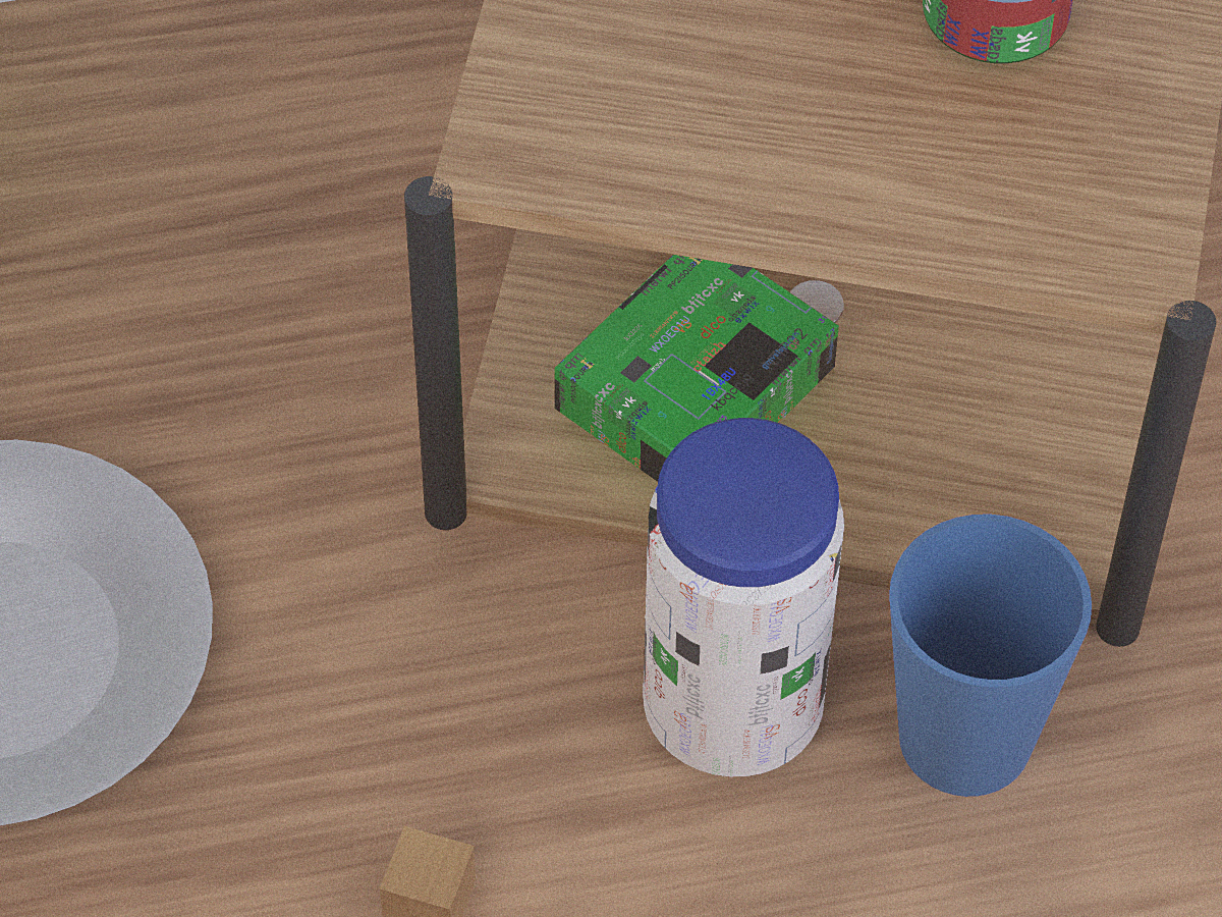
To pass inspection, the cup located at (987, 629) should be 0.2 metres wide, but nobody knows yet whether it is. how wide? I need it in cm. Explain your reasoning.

Depth ~ 130.7 cm
Edges: (894, 661), (1078, 648)
Span in the image = sqrt((1078 - 894)**2 + (661 - 648)**2) = 184 px
Focal length ~ 3690 px
Physical span = depth * span in the image / focal length = 130.7 * 184 / 3690 = 6.5 cm
